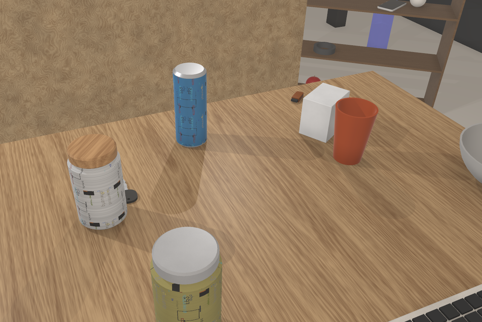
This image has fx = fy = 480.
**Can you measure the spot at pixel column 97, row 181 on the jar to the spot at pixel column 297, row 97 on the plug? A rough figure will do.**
About 19 inches apart.

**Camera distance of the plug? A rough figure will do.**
It's roughly 37 inches from the lens.

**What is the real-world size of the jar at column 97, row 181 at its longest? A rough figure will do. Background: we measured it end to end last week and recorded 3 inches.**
It's 3 inches.

